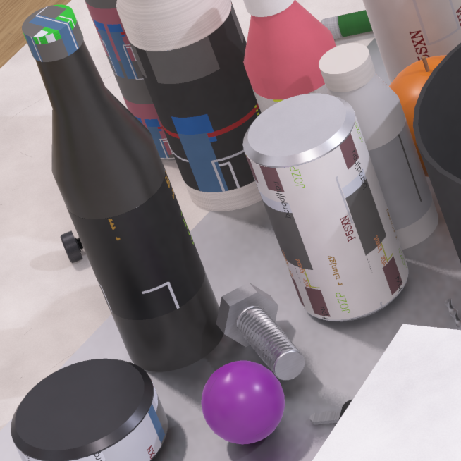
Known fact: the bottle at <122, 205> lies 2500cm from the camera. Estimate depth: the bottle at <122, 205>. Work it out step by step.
2500cm can't be right, so I'll go by the picture.
Physical size ≈ 5.9 cm
Edge pixels: (66, 206), (164, 167)
Size in the image = √((164 − 66)² + (206 − 167)²) = 105 px
Focal length ≈ 3200 px
Depth = focal length × physical size / size in the image = 3200 × 5.9 / 105 = 179.8 cm
